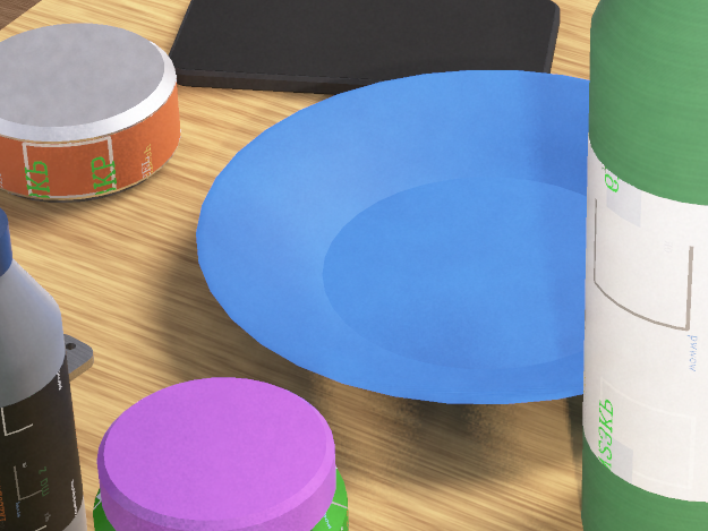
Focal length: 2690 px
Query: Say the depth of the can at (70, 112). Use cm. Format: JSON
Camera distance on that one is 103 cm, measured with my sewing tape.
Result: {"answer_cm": 103}
